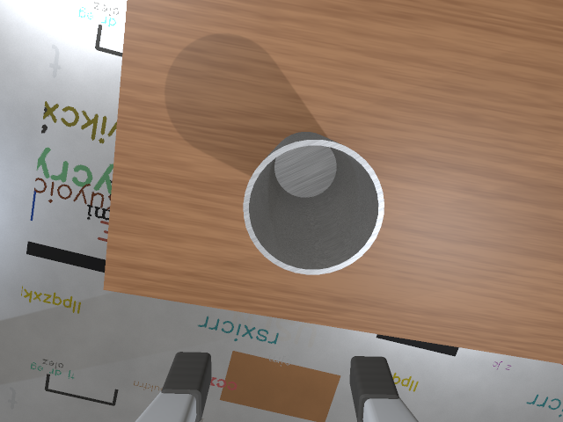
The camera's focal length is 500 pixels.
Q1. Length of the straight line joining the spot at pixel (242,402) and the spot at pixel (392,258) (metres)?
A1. 0.181 m

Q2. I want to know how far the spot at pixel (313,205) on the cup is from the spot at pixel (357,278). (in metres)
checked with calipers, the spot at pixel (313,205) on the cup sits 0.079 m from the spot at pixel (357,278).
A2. 0.079 m

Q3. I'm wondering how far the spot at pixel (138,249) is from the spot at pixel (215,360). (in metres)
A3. 0.114 m

